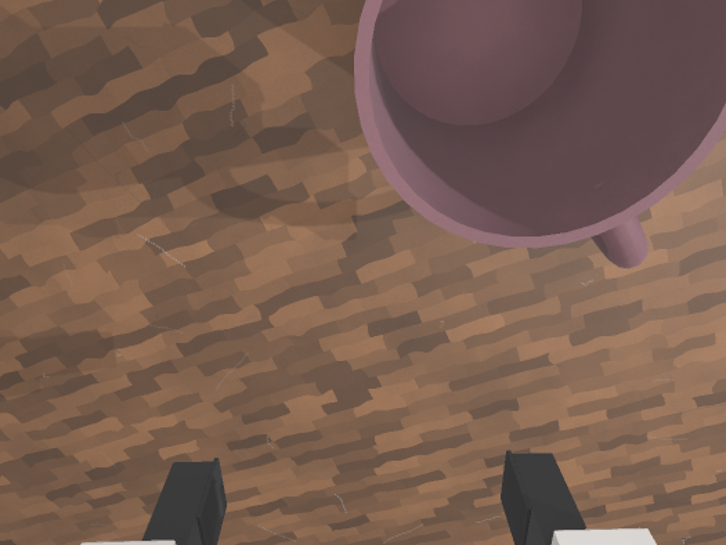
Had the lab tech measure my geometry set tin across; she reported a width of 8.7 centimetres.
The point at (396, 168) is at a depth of 11.7 centimetres.
